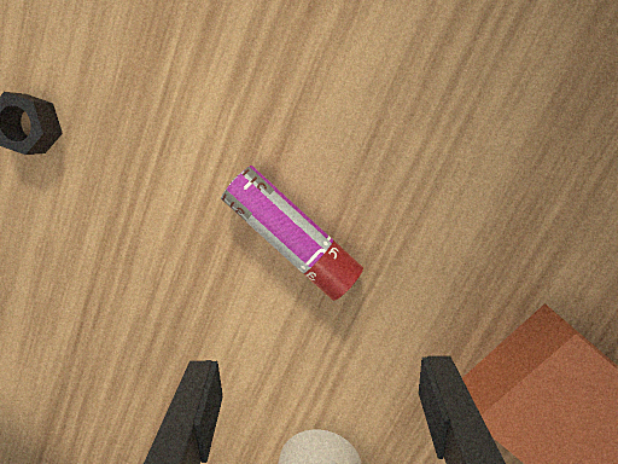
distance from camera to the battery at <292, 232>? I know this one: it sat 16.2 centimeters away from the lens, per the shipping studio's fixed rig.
16.2 centimeters
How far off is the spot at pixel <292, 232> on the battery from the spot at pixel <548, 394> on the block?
10.6 centimeters
